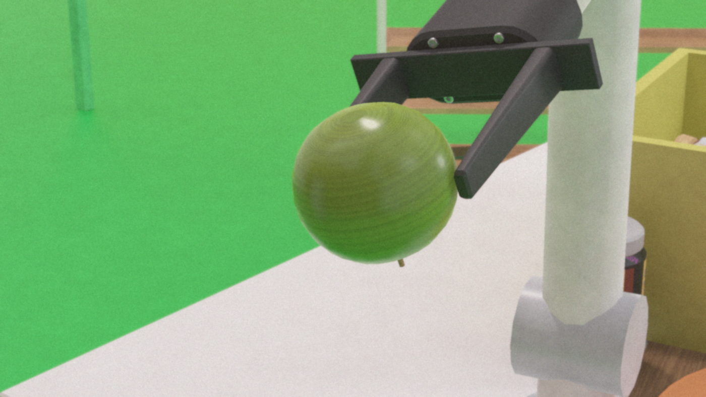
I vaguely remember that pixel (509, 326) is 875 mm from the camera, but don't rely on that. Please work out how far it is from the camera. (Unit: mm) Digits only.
1154

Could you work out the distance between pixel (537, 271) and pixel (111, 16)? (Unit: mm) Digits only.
3998

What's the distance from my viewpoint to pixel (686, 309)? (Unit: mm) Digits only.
1098

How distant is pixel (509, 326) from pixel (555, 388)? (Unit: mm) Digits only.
246

